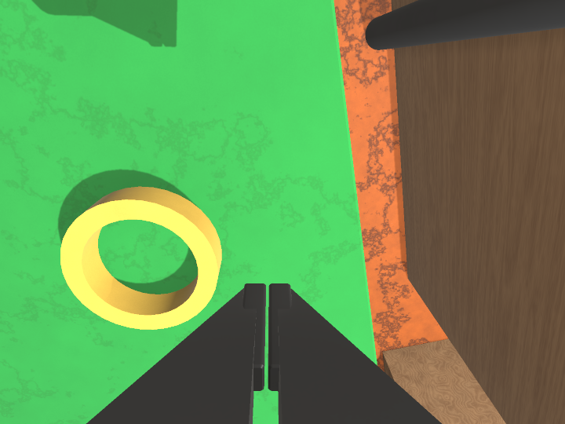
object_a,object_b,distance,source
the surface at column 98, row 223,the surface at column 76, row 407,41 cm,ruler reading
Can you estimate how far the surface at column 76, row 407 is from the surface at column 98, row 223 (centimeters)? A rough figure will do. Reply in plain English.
The direct distance between the surface at column 98, row 223 and the surface at column 76, row 407 works out to 41 cm.
